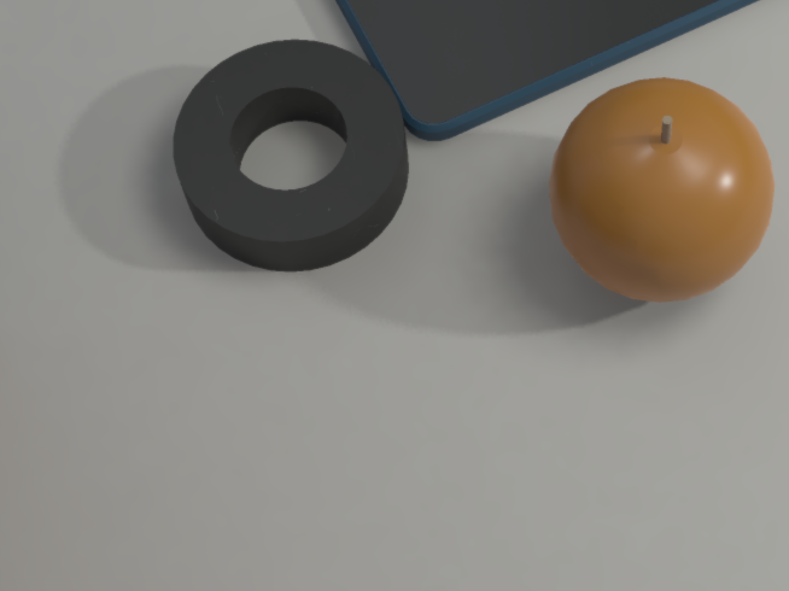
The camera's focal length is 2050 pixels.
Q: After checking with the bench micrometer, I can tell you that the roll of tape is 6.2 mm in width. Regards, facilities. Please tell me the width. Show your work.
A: 6.2 mm can't be right, so I'll go by the picture.
Depth ≈ 55.8 cm
Edge pixels: (180, 180), (404, 130)
Span in pixels = √((404 − 180)² + (180 − 130)²) = 230 px
Physical span = depth × span in pixels ÷ focal length = 55.8 × 230 ÷ 2050 = 6.3 cm
